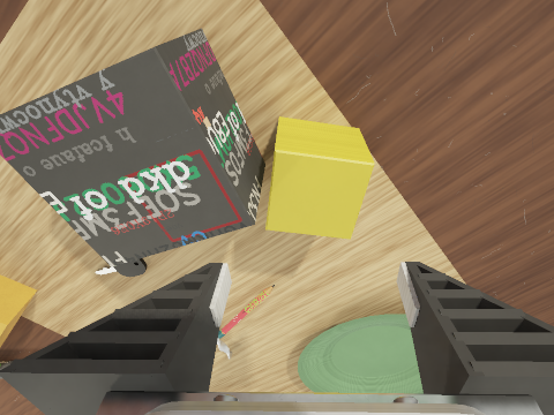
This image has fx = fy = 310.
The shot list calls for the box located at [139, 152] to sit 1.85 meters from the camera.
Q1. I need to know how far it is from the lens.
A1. Depth: 0.145 meters.

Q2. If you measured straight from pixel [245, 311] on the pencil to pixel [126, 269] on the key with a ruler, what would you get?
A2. They're about 0.113 meters apart.

